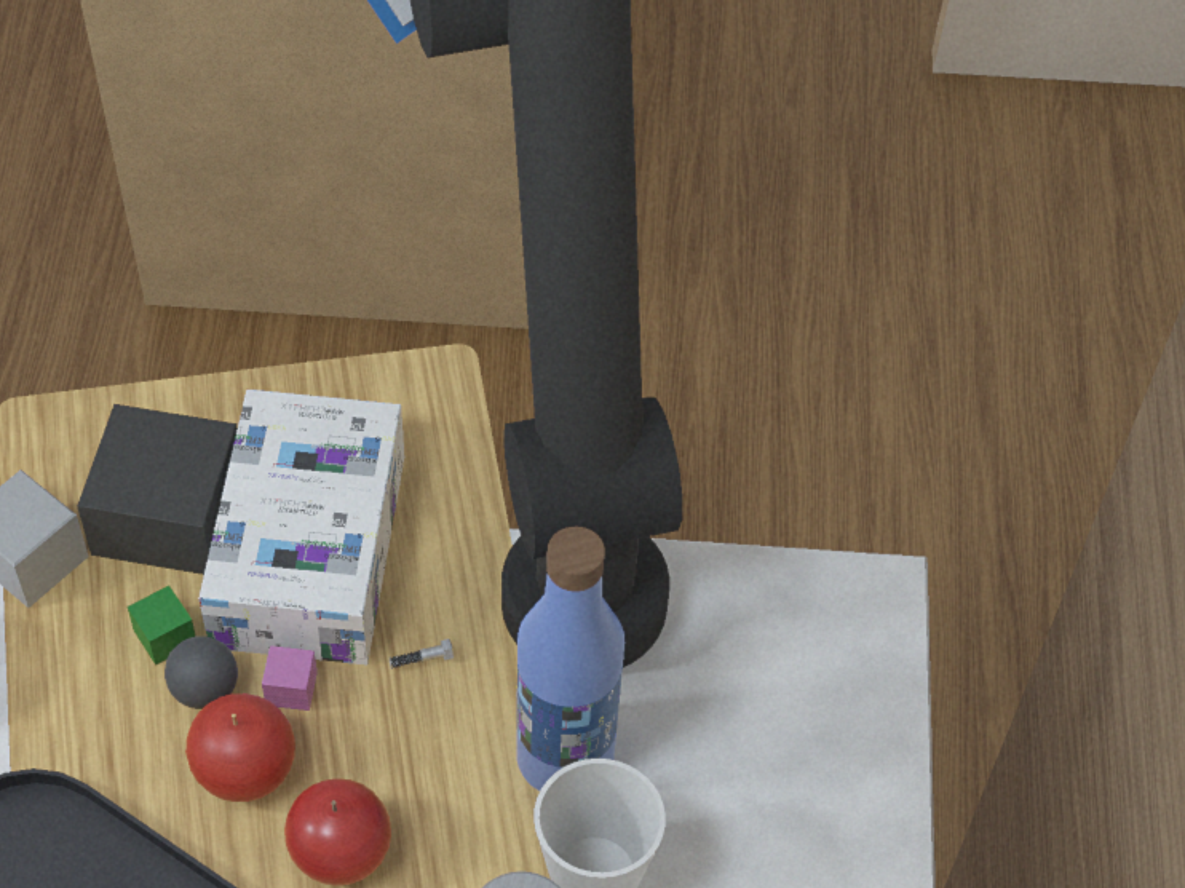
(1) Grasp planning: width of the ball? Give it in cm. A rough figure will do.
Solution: 4
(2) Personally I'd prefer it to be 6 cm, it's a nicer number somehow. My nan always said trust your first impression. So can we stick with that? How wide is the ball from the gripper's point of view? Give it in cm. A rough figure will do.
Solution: 4
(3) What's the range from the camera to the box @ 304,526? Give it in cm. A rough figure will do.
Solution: 138
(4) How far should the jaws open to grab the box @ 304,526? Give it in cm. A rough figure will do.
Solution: 11
